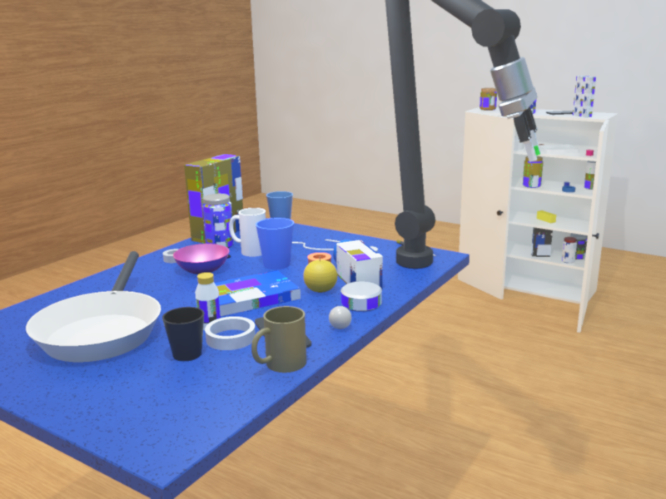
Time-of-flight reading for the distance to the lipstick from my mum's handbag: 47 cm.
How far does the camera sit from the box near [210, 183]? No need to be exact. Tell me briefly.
Depth: 174 cm.
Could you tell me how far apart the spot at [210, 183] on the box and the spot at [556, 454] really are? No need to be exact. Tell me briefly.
About 139 cm apart.
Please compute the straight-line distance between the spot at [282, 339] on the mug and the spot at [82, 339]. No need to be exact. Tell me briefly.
Straight line: 41 cm.
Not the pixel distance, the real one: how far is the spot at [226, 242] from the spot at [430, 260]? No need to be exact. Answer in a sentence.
They're about 53 cm apart.
